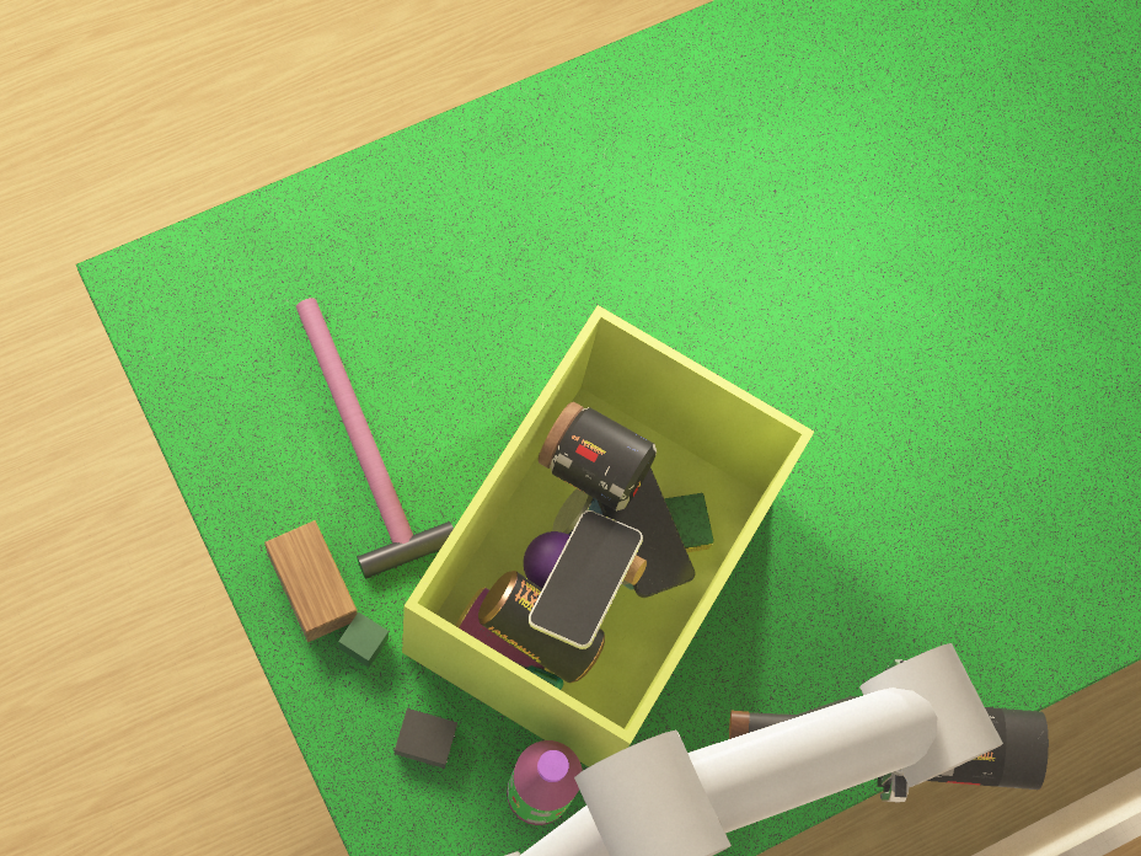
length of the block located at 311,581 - 0.12 m.
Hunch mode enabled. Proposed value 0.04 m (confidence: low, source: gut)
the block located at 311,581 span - 0.12 m.
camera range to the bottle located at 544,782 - 1.93 m.
